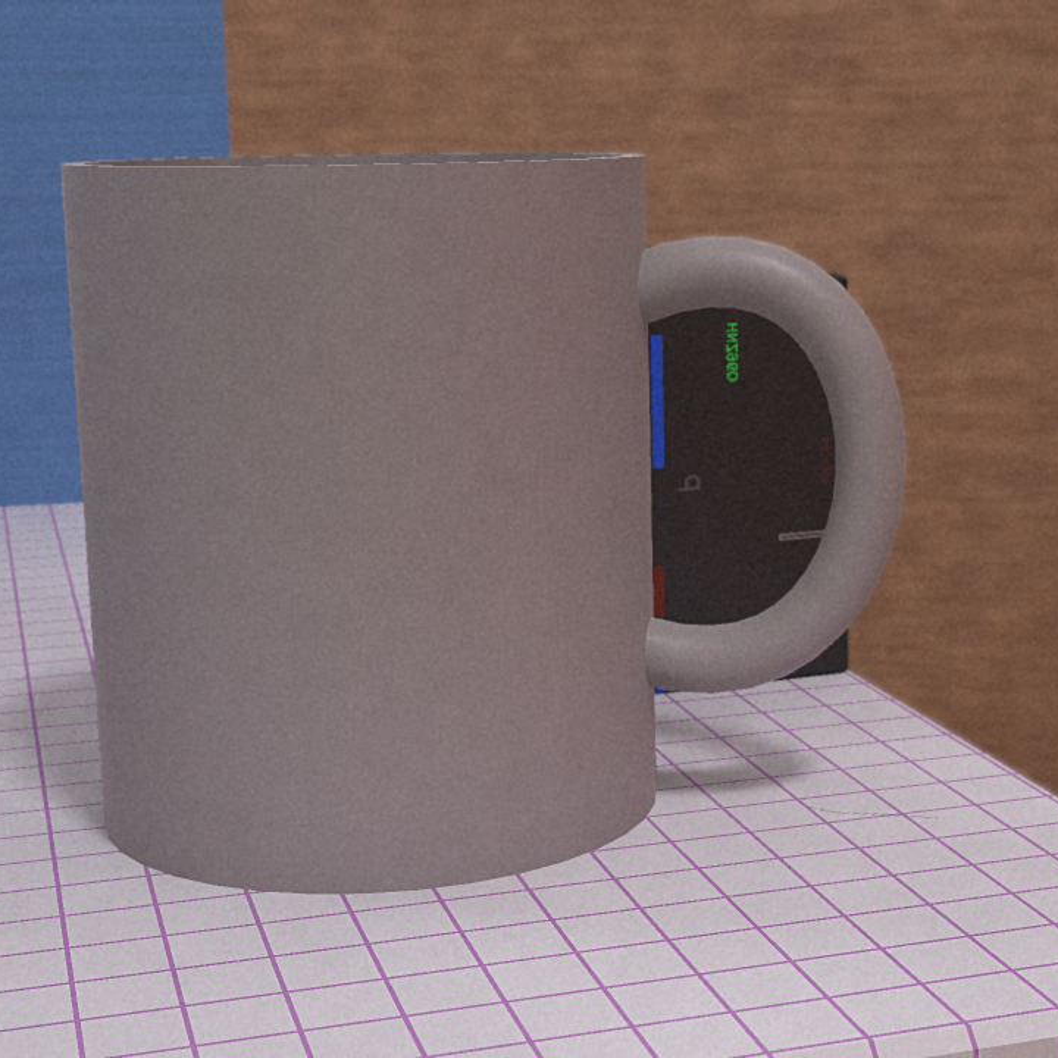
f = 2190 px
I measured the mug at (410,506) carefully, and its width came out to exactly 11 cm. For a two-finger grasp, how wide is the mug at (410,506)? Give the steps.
Physical size ≈ 11.0 cm (your figure)
So the width is 11.0 cm.
